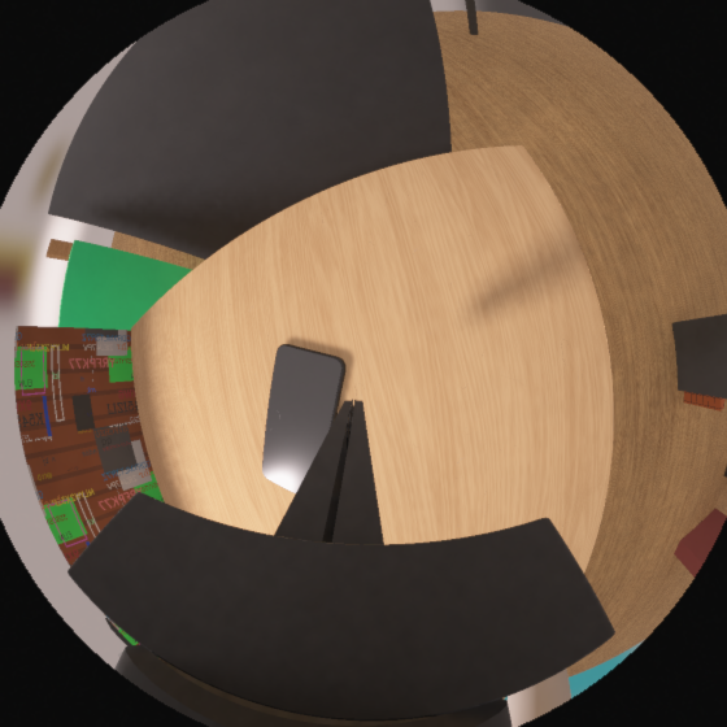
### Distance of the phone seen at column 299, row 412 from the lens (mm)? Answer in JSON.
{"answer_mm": 225}

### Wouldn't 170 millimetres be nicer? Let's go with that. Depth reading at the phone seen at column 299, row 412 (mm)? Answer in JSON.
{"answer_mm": 225}

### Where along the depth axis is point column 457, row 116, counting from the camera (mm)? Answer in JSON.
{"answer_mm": 762}

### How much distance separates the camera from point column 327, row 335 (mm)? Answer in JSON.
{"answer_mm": 223}

